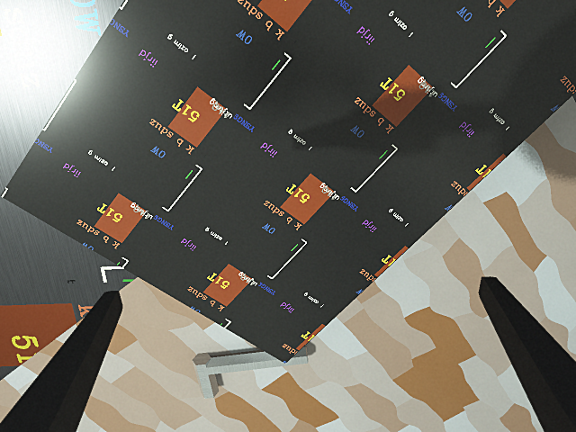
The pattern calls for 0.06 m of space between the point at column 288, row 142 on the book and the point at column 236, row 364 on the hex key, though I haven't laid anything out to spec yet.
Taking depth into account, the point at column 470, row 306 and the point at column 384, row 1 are 0.16 m apart.
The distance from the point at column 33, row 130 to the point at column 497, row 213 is 0.2 m.
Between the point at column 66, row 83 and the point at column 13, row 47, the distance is 0.02 m.
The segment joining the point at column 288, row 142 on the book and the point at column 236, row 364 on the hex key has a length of 0.13 m.
